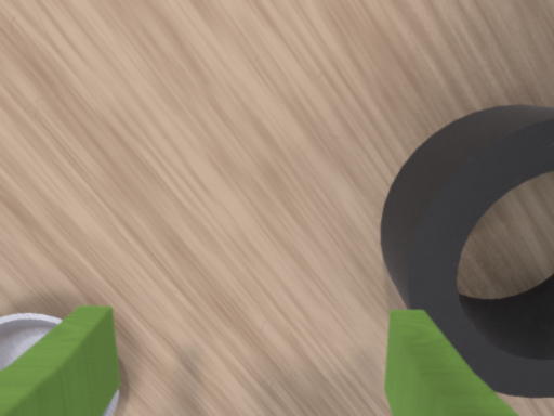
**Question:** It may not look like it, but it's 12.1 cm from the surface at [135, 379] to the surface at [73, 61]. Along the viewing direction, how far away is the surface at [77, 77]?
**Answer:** 13.8 cm.

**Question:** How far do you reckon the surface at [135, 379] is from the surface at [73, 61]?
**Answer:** 12.1 cm.

